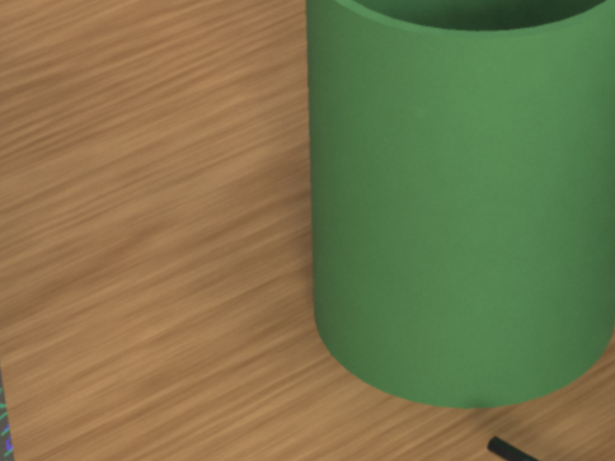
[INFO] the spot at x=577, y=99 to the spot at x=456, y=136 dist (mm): 28
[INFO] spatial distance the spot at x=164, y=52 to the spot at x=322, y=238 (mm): 151
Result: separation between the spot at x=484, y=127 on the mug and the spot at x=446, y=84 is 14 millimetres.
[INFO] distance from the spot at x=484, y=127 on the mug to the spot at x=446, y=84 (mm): 14
